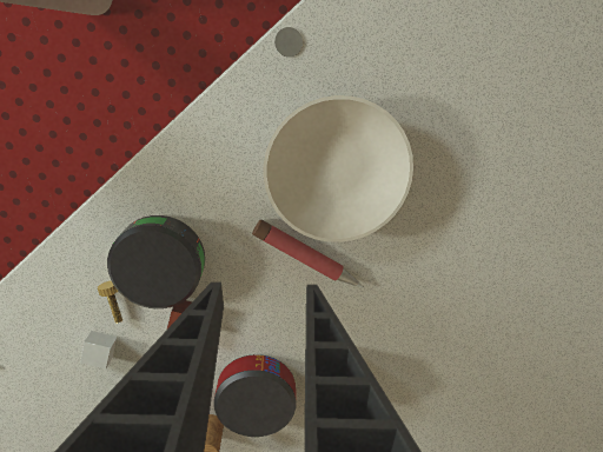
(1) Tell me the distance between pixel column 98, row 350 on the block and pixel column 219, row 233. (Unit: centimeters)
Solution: 17.2cm
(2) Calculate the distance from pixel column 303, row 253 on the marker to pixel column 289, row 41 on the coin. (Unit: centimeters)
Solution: 18.9cm
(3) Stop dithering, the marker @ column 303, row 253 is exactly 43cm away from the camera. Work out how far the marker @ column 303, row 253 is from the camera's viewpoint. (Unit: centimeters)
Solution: 43cm
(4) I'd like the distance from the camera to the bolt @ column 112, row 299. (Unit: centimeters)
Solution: 44.5cm
